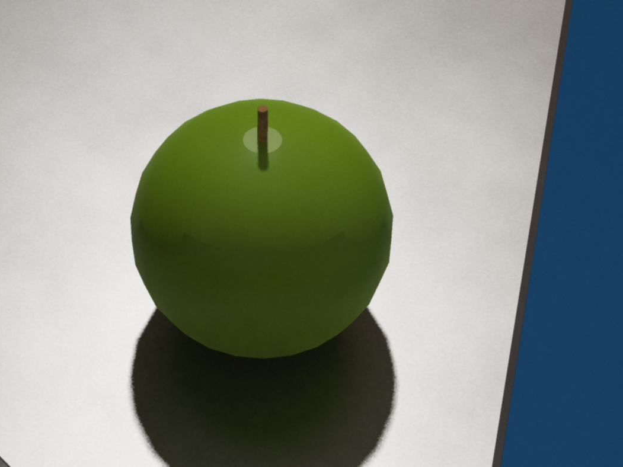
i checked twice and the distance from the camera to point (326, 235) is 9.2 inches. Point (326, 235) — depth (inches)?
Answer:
9.2 inches
